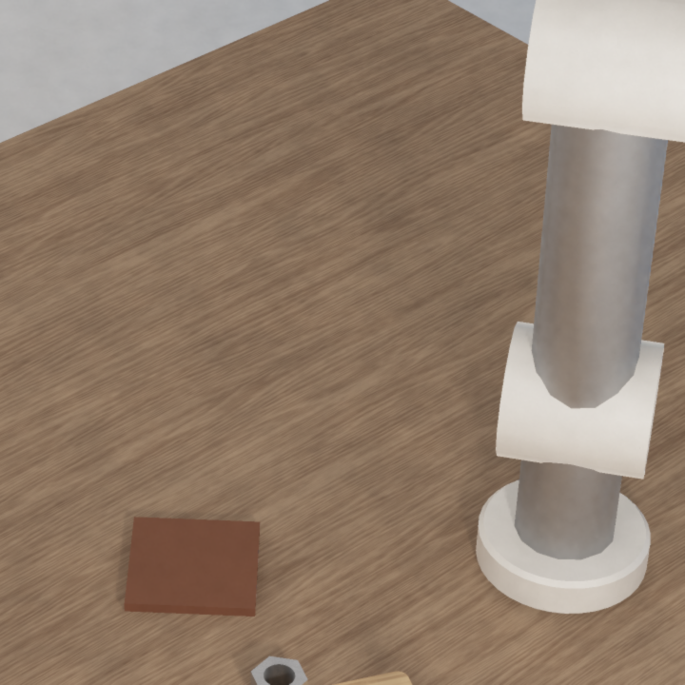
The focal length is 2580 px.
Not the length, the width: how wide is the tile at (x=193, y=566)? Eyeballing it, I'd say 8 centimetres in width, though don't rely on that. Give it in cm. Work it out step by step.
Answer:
Distance ≈ 209.7 cm
Opposite edges: (129, 563), (257, 569)
Apparent size = √((257 - 129)² + (569 - 563)²) = 128 px
Physical size = distance · apparent size / focal length = 209.7 · 128 / 2580 = 10.4 cm
